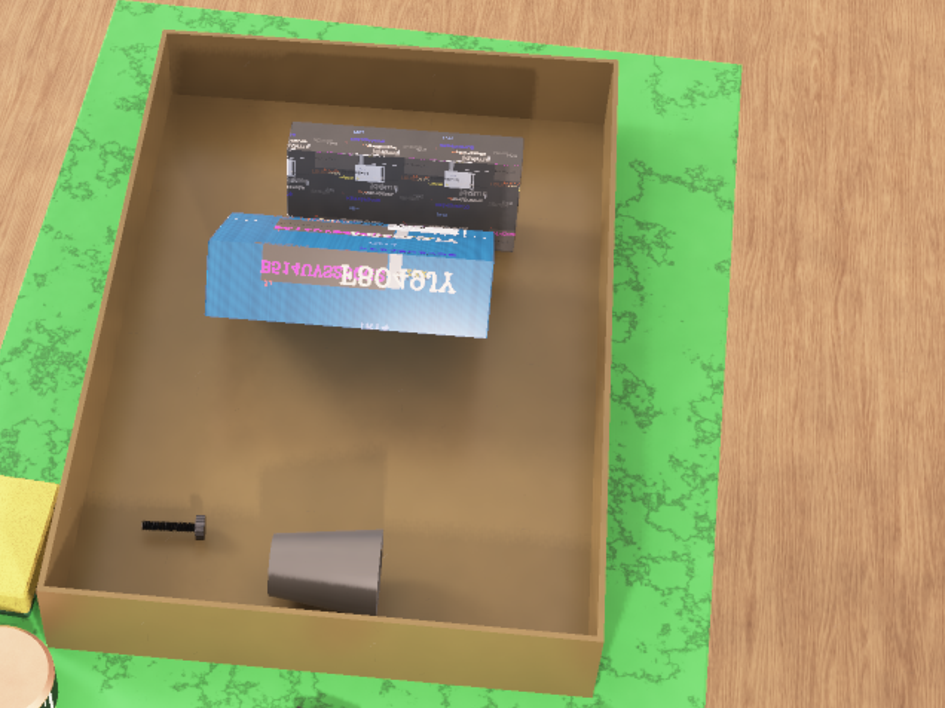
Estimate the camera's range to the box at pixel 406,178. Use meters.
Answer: 1.71
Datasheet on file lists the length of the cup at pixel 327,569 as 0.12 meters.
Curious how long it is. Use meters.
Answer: 0.12
